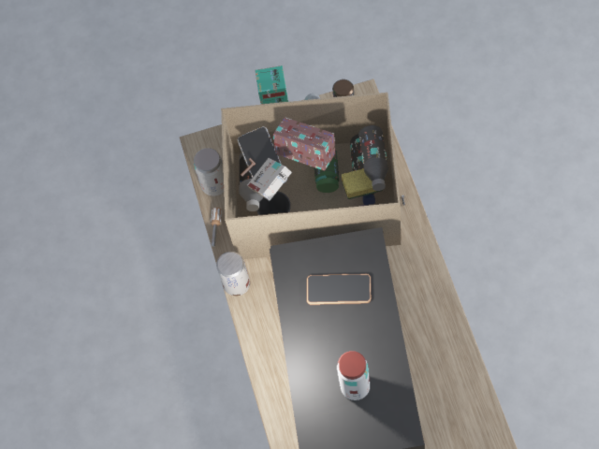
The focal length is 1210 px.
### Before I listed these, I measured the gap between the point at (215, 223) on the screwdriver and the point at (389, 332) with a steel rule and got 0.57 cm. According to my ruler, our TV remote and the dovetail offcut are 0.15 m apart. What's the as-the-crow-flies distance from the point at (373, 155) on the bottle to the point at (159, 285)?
1.35 m

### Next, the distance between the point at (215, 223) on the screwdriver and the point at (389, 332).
I think there's been a mix-up: it looks like 0.57 m, not 0.57 cm.

